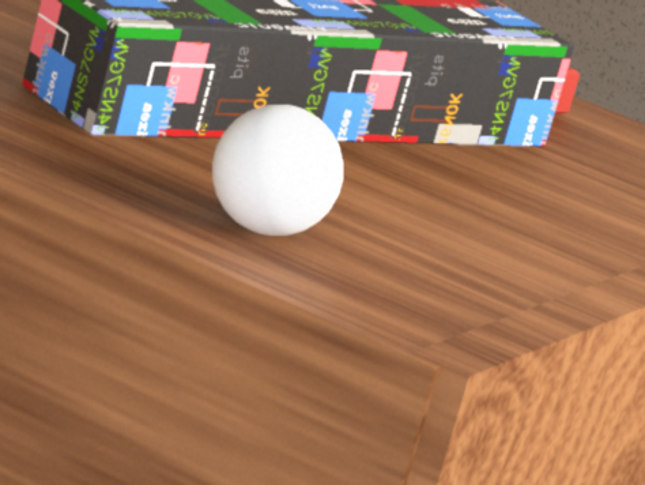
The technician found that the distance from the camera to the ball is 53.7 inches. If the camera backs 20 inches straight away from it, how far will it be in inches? 73.7 inches.
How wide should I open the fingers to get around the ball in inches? Roughly 1.9 inches.
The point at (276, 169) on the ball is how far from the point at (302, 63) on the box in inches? Roughly 5.8 inches.
